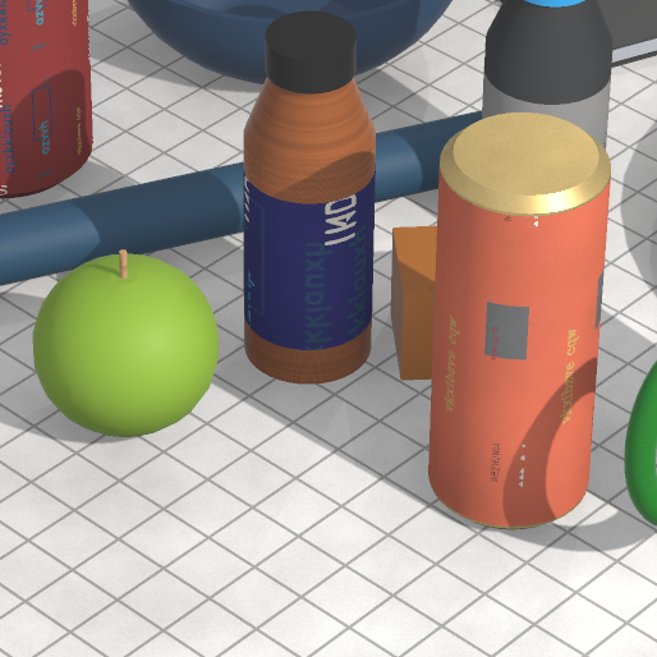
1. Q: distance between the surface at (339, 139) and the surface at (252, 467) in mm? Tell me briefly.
approx 114 mm
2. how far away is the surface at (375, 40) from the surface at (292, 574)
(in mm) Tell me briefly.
260 mm or so.
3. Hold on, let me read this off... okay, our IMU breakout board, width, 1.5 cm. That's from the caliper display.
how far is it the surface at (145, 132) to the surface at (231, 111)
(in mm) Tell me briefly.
That's roughly 36 mm.
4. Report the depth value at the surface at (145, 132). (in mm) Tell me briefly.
Estimated at 1310 mm.
